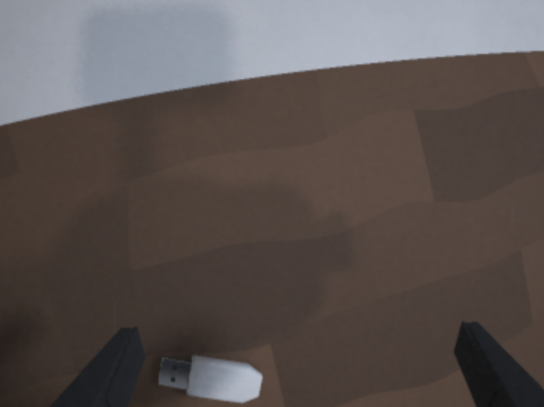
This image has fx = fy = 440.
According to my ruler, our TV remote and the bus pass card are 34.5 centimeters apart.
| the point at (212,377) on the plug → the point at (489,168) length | 16.6 centimeters. |
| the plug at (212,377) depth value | 16.8 centimeters. |
